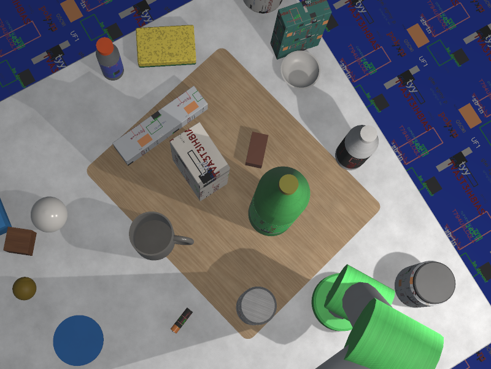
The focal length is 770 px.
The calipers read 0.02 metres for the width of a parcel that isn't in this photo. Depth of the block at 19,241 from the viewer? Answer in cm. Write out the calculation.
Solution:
Actual span ≈ 5.3 cm
Edge pixels: (5, 238), (34, 243)
Apparent span = √((34 - 5)² + (243 - 238)²) = 29 px
Depth = focal length × actual span / apparent span = 770 × 5.3 / 29 = 140.7 cm
